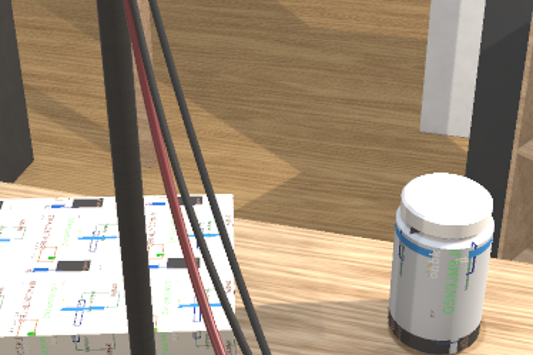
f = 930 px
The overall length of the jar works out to 13.2 centimetres.
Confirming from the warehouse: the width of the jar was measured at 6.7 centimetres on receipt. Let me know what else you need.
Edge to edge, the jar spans 6.7 centimetres.
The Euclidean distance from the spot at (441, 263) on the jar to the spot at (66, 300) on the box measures 26.6 centimetres.
